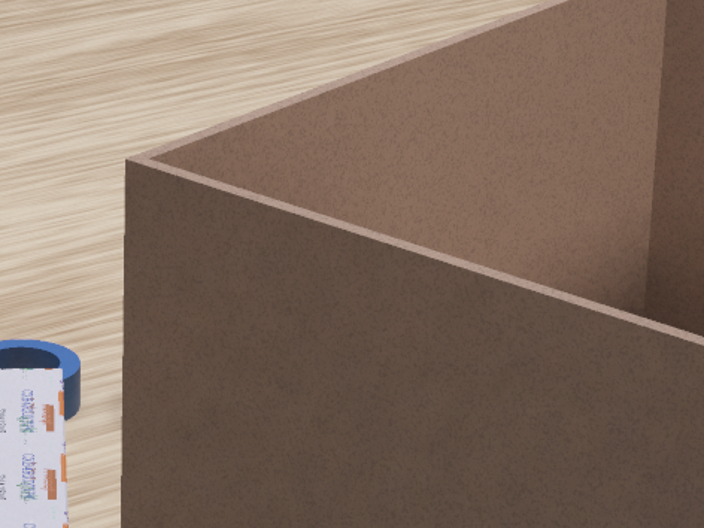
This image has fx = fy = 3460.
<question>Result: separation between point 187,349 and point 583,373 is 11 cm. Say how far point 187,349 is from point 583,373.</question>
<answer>Straight line: 11 cm.</answer>
